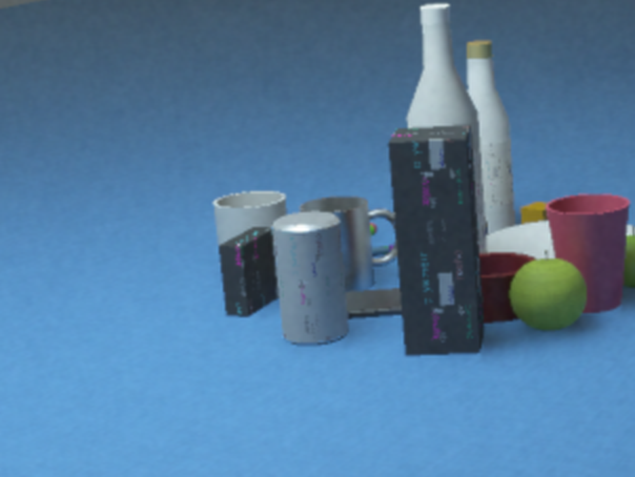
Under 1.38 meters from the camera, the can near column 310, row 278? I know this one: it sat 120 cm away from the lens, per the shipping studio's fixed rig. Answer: yes
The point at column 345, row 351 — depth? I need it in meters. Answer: 1.2 meters
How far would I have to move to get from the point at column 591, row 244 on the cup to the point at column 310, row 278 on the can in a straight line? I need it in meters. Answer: 0.21 meters
